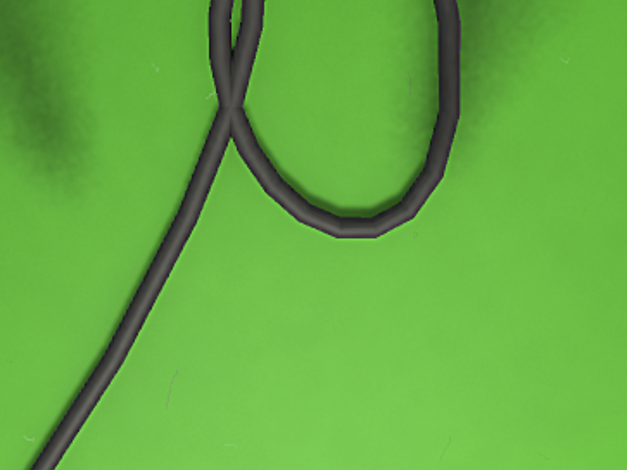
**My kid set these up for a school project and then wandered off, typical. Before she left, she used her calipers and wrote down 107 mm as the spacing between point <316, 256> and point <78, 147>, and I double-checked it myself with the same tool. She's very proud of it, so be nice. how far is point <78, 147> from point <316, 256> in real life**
107 mm.

